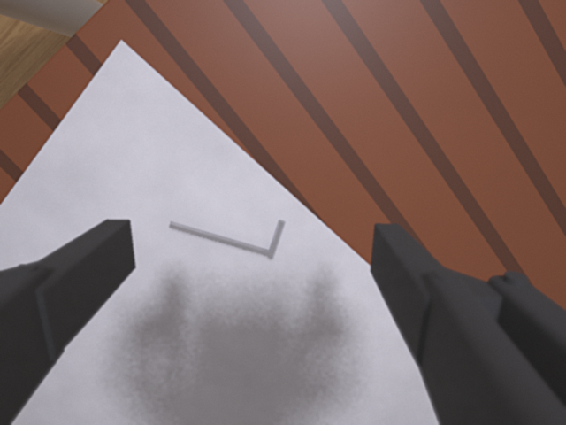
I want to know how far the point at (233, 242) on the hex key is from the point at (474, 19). 7.6 inches
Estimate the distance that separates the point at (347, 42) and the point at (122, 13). 5 inches
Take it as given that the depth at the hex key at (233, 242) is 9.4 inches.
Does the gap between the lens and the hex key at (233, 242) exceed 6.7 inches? yes
